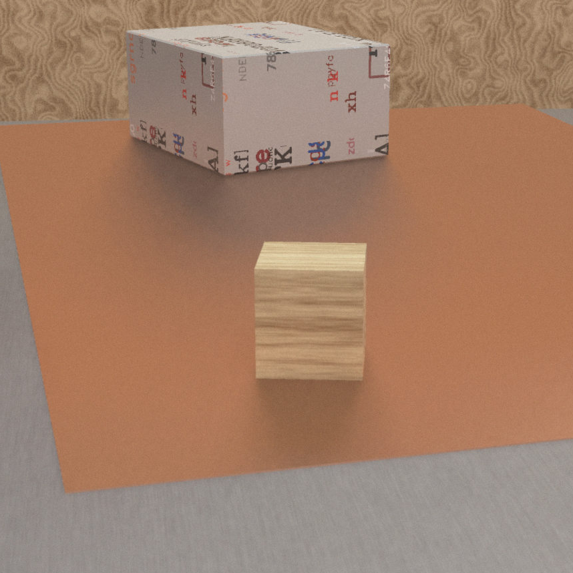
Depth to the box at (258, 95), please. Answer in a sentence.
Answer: Measured from the camera, the box at (258, 95) is 656 millimetres away.
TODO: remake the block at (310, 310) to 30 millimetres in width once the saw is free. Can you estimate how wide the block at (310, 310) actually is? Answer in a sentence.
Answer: Width-wise, the block at (310, 310) comes in at 31 millimetres.
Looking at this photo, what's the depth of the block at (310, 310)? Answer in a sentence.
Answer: The range from the camera to the block at (310, 310) is 401 millimetres.
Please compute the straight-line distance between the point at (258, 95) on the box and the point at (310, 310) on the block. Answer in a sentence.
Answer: The direct distance between the point at (258, 95) on the box and the point at (310, 310) on the block works out to 275 millimetres.
